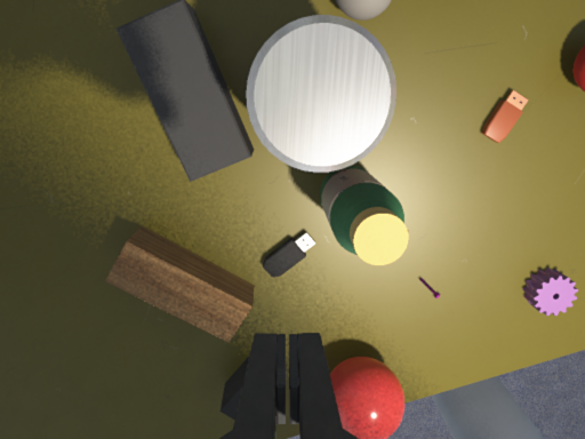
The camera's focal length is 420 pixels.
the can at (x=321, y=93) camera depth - 19.9 cm
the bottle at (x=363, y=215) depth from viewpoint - 22.8 cm
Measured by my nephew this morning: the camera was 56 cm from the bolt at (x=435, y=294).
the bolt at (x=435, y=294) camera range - 56 cm
